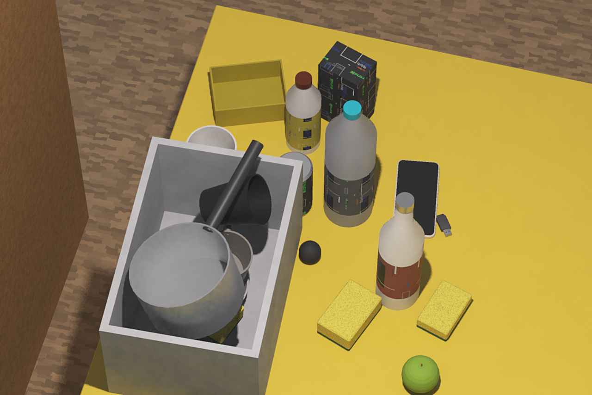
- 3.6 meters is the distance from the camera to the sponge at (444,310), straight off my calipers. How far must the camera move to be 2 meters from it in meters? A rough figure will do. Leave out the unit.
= 1.6
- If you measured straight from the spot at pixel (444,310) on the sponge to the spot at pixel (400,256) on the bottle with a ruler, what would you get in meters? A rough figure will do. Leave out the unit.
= 0.2
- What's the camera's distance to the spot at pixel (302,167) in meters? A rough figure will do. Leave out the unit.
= 3.5
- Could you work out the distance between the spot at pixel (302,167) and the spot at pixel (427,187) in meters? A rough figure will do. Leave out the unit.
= 0.3
